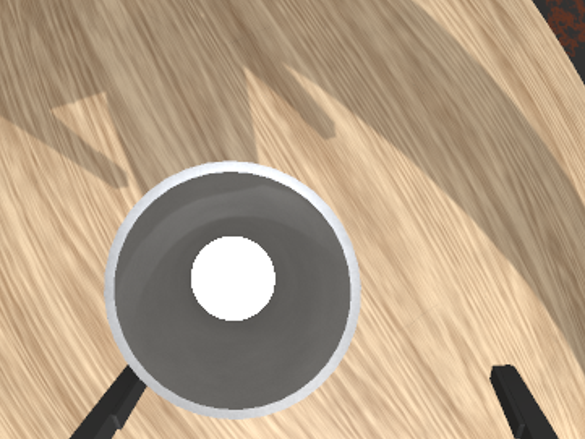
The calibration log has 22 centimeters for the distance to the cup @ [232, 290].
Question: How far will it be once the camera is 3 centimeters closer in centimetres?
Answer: 19

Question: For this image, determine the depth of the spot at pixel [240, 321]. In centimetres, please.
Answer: 21.5

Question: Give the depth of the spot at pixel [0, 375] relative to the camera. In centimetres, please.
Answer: 19.8

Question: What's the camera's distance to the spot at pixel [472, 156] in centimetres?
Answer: 25.3

